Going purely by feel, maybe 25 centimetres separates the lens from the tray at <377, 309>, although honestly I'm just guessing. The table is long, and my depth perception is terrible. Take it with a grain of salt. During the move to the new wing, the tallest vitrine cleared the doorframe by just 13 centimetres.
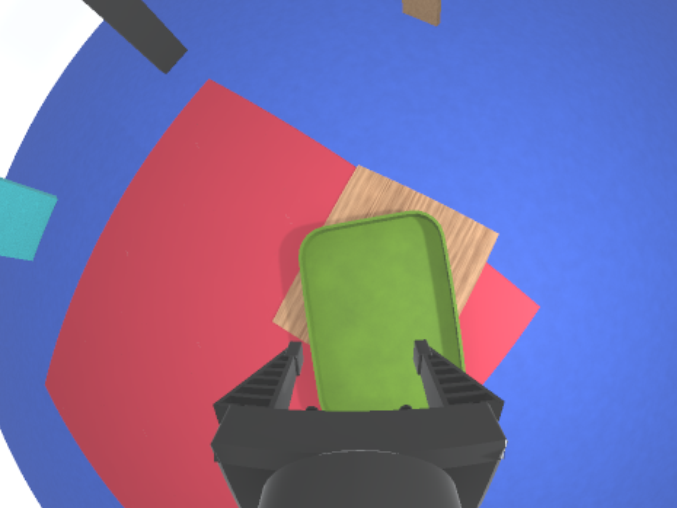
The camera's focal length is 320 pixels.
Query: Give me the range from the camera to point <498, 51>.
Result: 129.2 centimetres.
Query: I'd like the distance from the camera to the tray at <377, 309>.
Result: 41.9 centimetres.
